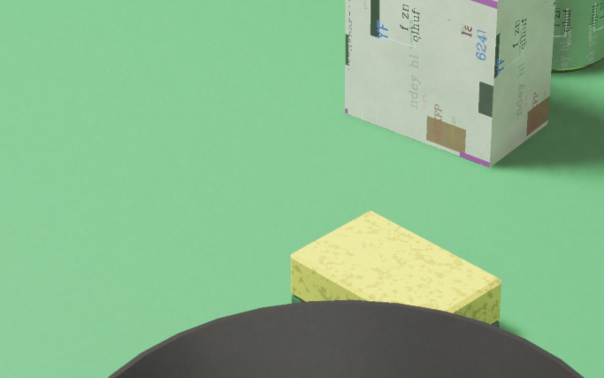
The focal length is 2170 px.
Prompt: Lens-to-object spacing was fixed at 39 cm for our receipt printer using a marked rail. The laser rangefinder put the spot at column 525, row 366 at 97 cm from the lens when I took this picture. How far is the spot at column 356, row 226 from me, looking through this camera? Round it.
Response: 108 cm

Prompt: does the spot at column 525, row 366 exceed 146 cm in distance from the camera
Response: no

